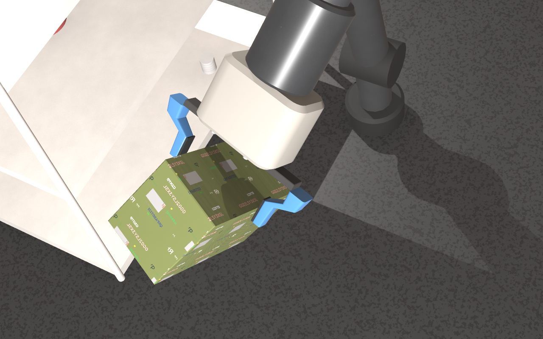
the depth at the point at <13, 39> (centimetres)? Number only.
75
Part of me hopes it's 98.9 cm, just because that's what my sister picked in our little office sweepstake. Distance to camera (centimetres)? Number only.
75
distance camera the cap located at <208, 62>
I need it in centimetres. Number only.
114
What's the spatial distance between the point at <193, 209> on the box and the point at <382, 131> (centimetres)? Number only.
45.9
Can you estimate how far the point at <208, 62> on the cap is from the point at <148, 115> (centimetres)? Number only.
9.9
